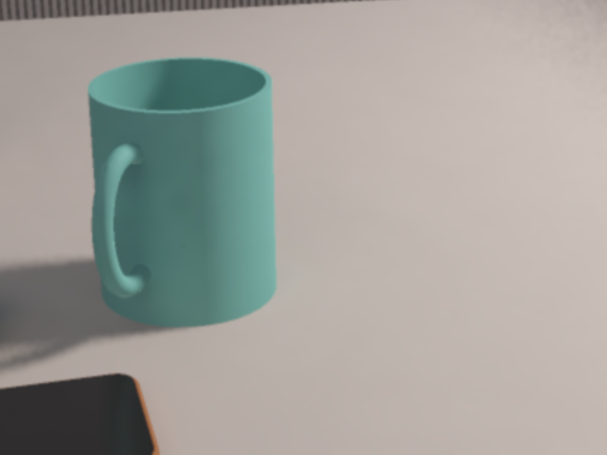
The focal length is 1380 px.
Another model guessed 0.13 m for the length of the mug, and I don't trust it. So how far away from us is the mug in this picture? 0.647 m.
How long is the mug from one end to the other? 0.141 m.
